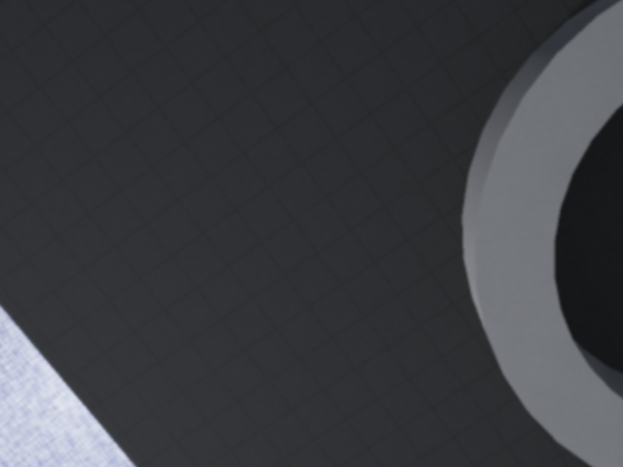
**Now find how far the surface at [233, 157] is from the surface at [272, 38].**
2.6cm

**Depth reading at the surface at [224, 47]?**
17.8cm

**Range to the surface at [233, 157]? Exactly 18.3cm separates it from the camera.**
18.3cm

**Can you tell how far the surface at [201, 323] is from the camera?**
19.1cm

